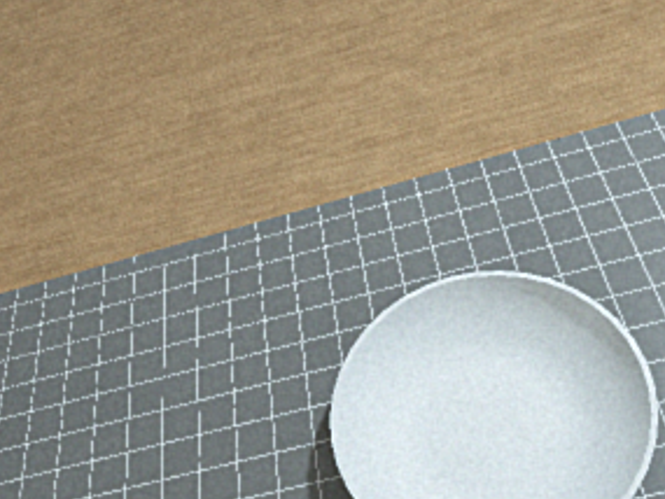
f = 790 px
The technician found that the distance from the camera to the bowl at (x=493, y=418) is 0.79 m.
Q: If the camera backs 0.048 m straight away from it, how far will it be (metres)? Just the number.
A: 0.838
